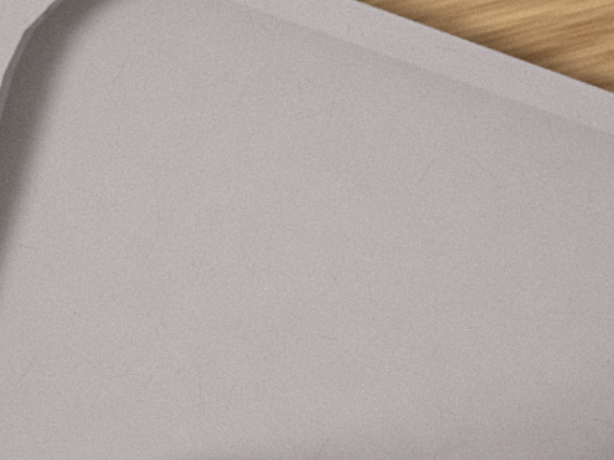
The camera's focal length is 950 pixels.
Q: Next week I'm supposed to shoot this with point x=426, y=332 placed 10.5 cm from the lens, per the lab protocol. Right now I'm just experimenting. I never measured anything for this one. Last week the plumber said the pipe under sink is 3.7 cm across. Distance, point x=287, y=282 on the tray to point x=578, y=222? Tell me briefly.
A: The distance is about 5.7 cm.
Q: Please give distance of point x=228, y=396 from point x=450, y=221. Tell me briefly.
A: About 5.5 cm apart.
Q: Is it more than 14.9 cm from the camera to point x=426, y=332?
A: Yep
